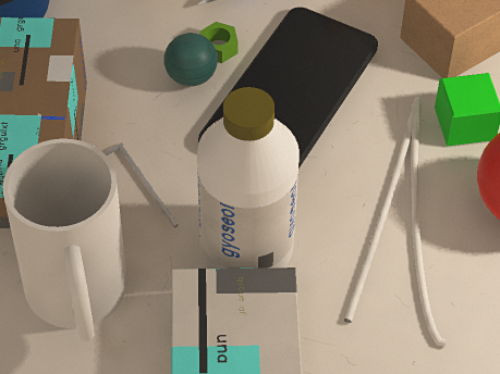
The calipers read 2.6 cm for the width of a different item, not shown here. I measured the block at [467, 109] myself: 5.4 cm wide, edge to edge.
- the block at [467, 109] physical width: 5.4 cm
